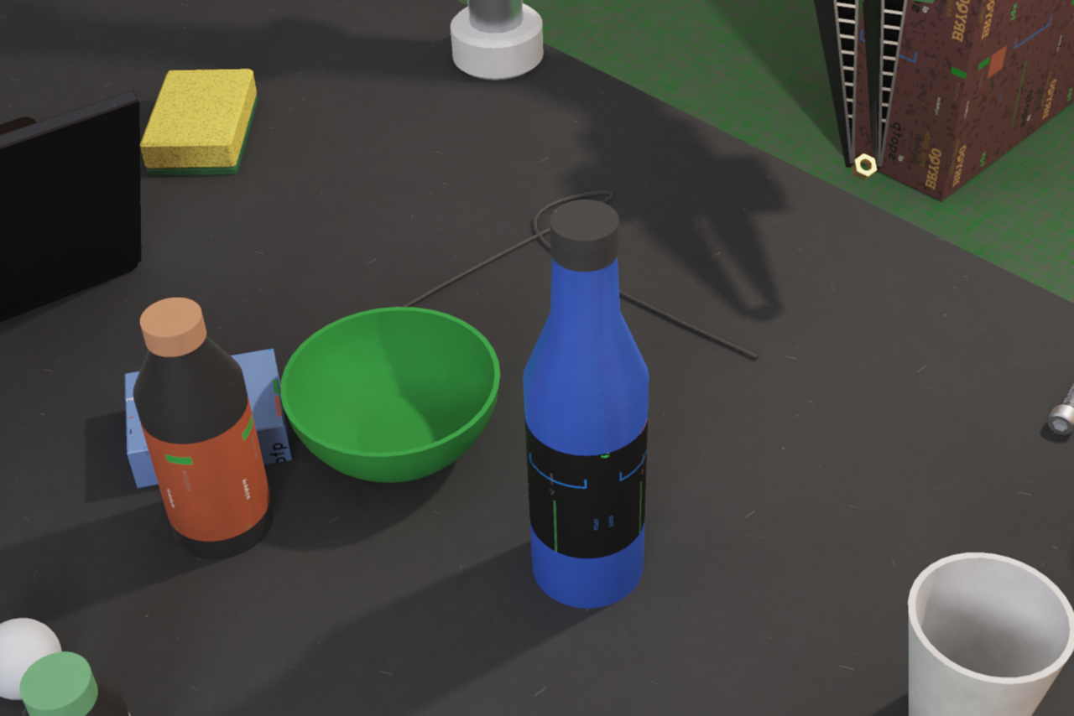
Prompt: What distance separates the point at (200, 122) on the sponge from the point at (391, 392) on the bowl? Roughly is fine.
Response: 31cm.

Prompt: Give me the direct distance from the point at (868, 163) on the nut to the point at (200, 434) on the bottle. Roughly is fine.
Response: 43cm.

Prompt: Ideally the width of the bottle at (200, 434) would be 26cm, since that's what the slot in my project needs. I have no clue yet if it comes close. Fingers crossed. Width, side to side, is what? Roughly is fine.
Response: 5cm.

